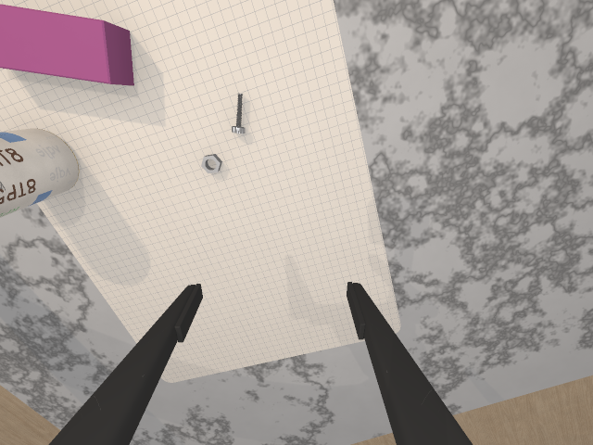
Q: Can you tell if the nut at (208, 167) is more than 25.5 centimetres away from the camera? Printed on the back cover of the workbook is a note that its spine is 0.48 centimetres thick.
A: Yes
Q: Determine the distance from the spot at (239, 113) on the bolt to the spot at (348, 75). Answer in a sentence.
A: The segment joining the spot at (239, 113) on the bolt and the spot at (348, 75) has a length of 12 centimetres.
